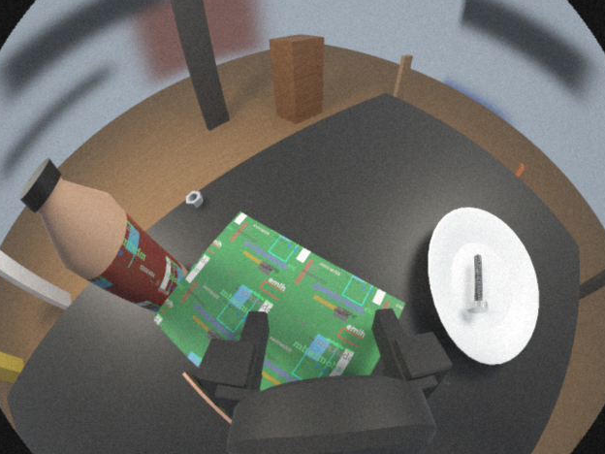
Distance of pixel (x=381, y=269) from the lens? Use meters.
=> Estimated at 0.204 m.
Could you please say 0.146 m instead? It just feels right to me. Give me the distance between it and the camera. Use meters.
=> It's 0.204 m away.
